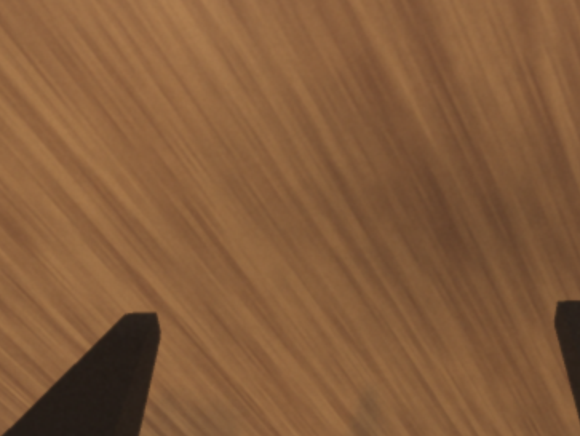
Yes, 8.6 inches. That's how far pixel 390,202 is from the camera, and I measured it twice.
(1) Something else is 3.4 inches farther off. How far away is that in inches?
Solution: 12 inches
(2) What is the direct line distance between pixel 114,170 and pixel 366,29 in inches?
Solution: 3.2 inches
